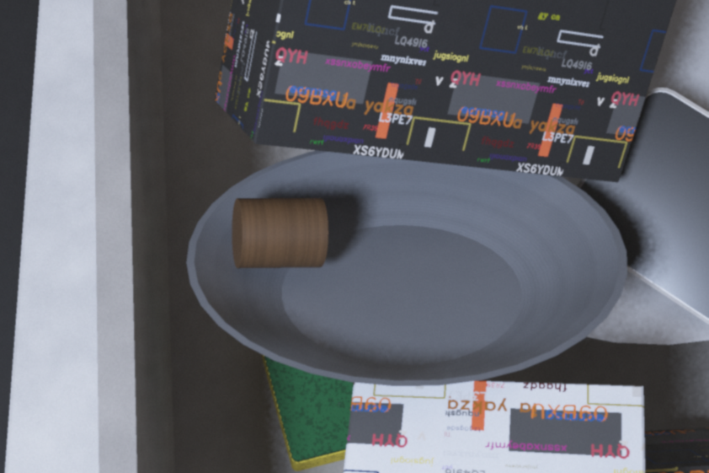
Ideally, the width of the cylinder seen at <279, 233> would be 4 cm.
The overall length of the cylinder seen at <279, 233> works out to 4 cm.
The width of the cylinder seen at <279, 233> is 3 cm.
